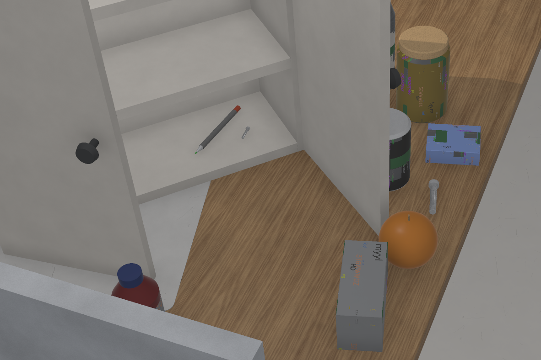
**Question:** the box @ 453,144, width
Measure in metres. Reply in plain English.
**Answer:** The span of the box @ 453,144 from edge to edge is 0.08 metres.

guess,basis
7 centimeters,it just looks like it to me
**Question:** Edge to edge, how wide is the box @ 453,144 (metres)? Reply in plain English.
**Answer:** For the box @ 453,144, the width is 0.08 metres.

